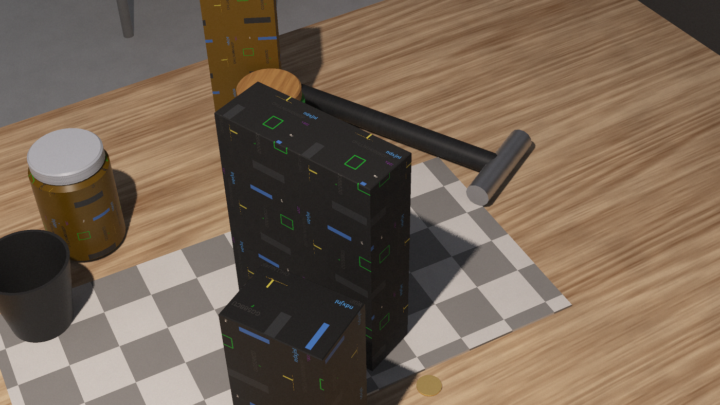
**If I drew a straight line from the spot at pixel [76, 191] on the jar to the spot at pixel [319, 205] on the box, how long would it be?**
Around 0.281m

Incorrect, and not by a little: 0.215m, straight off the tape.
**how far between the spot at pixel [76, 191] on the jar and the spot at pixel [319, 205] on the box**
0.215m

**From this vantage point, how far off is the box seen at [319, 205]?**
Around 0.657m

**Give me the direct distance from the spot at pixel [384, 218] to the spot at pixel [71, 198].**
Around 0.261m

